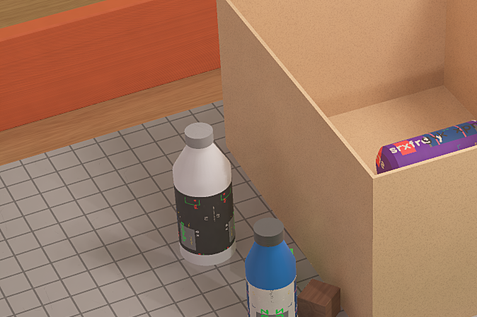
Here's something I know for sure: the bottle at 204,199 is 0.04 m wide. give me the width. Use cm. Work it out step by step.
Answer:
Actual size ≈ 4.0 cm (given)
No estimate is needed, so the answer is 4.0 cm.
